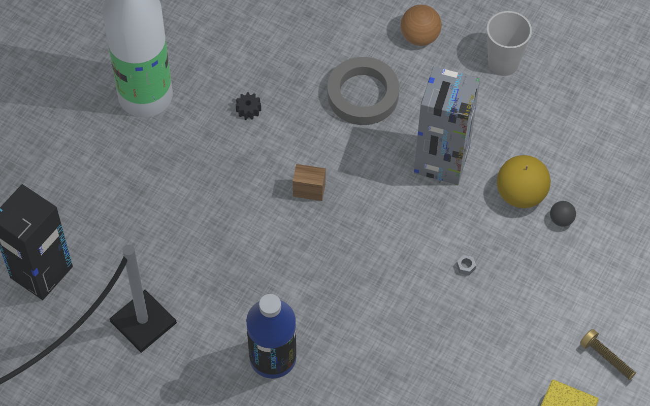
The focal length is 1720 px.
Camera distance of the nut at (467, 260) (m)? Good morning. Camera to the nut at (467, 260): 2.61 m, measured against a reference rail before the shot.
2.61 m.
